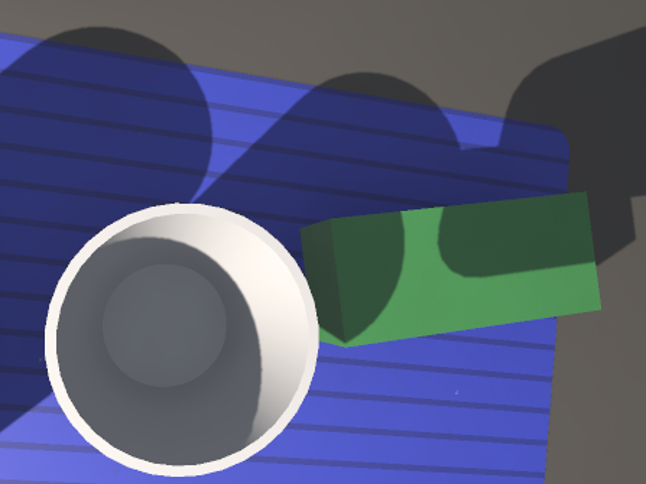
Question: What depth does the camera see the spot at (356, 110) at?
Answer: Roughly 33.1 cm

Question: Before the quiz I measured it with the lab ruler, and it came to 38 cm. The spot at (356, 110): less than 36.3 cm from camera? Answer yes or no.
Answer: No

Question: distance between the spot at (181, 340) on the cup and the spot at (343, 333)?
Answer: Roughly 7.7 cm

